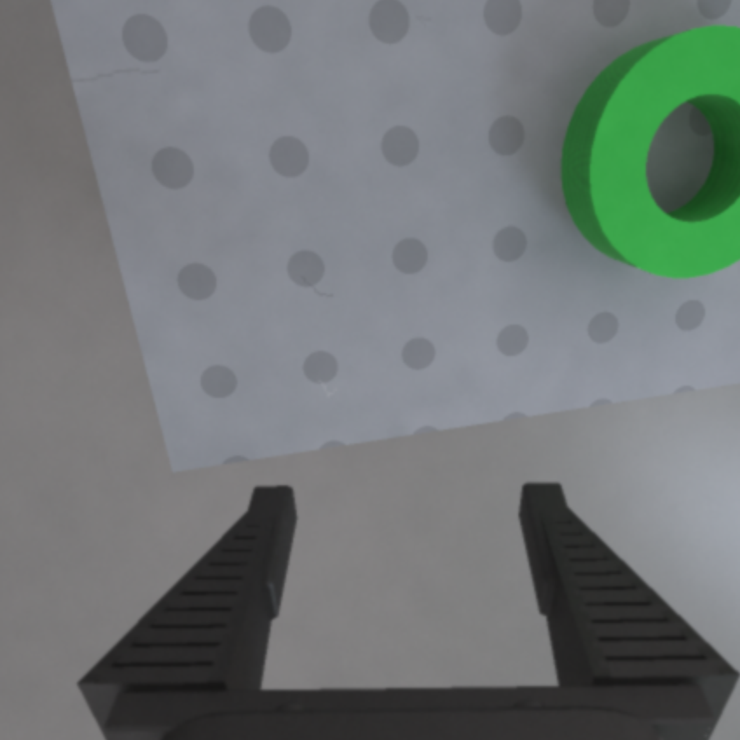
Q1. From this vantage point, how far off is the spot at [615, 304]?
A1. 0.191 meters

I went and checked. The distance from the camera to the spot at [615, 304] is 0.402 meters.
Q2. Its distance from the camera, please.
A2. 0.402 meters

